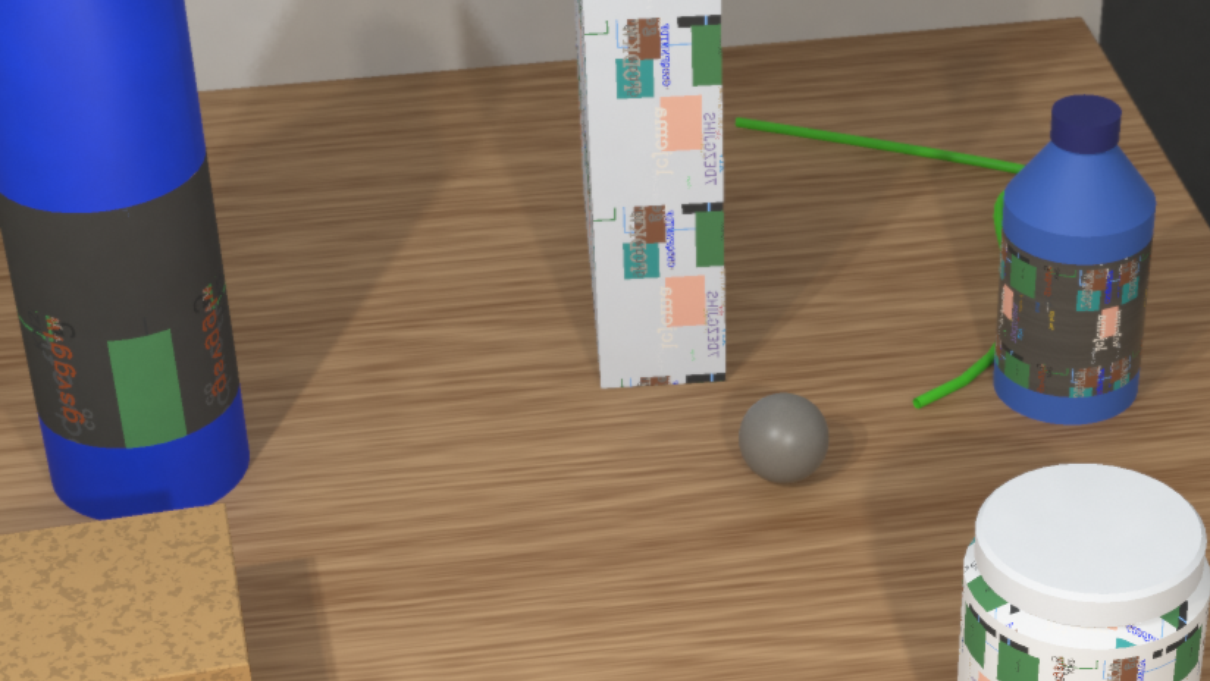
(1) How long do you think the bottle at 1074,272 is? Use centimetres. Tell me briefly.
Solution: Around 14.9 centimetres long.
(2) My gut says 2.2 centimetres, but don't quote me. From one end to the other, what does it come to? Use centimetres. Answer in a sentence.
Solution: It's about 14.9 centimetres long.
